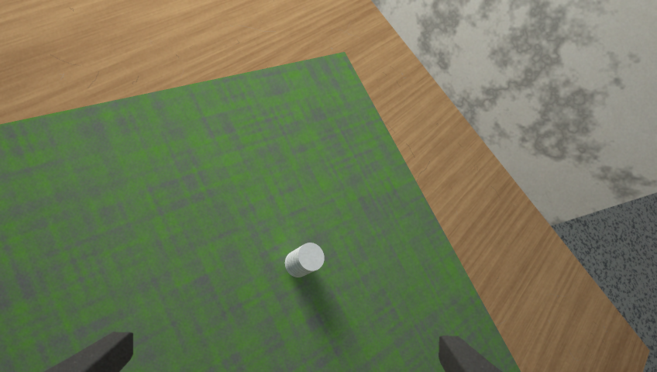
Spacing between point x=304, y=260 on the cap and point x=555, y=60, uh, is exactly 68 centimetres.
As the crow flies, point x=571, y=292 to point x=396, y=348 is 22.7 centimetres.
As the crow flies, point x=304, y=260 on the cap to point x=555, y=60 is 68 centimetres.
